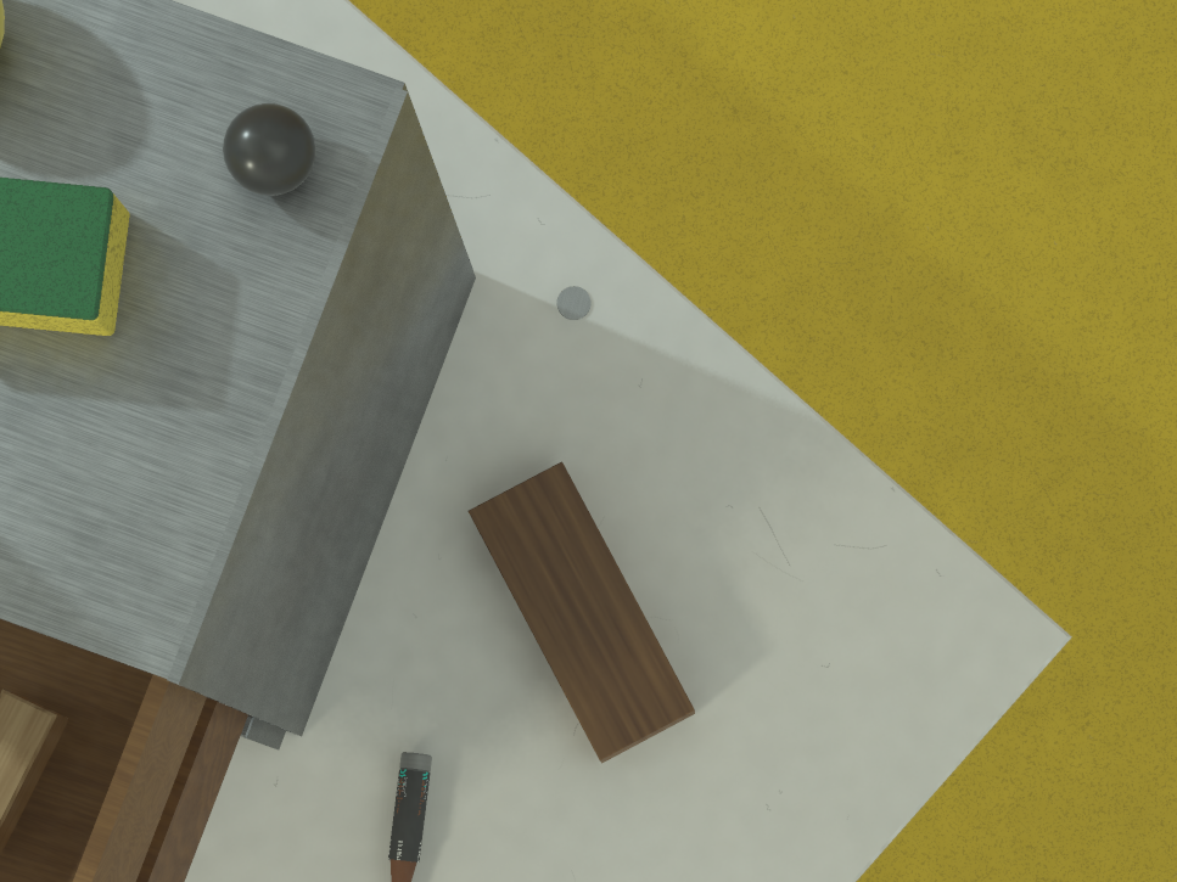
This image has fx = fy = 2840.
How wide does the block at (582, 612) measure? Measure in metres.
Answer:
Approximately 0.06 m
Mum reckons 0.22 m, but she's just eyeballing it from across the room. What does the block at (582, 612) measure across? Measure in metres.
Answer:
Approximately 0.06 m
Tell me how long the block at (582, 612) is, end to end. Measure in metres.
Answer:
Approximately 0.16 m
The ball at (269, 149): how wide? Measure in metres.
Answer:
Approximately 0.04 m
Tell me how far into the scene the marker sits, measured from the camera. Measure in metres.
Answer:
Approximately 1.57 m
